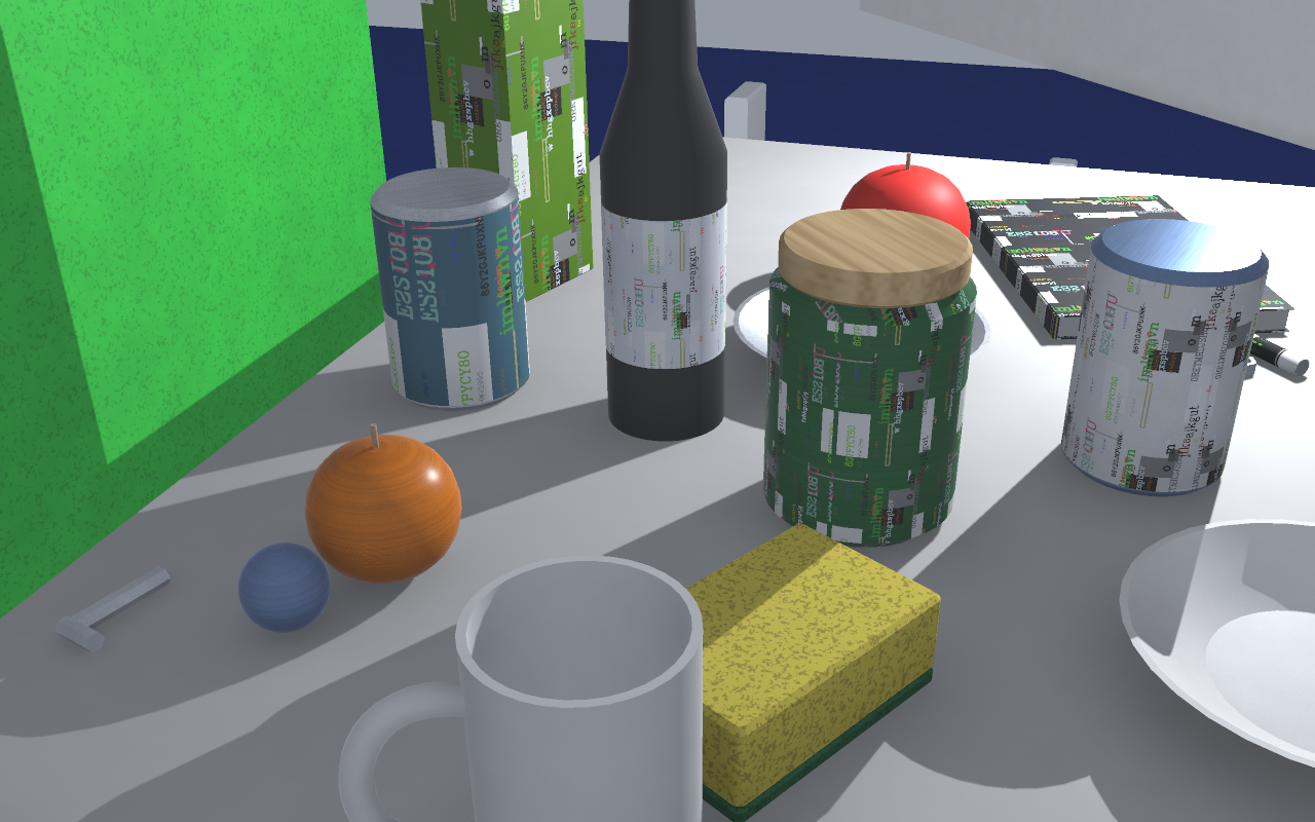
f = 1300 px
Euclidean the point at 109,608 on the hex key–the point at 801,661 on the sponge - 28 centimeters.
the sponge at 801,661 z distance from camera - 43 centimeters.
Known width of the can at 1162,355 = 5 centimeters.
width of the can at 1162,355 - 5 centimeters.
